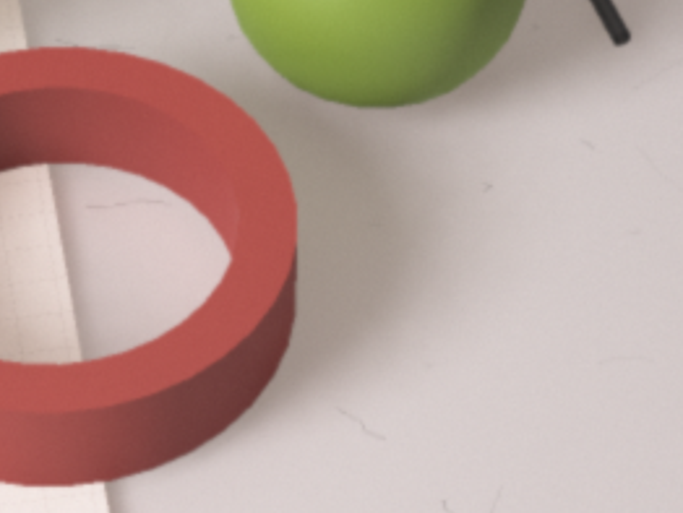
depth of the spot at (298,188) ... 72.8 centimetres.
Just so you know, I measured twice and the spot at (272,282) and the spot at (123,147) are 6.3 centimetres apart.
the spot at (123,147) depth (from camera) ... 72 centimetres.
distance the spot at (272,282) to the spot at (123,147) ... 6.3 centimetres.
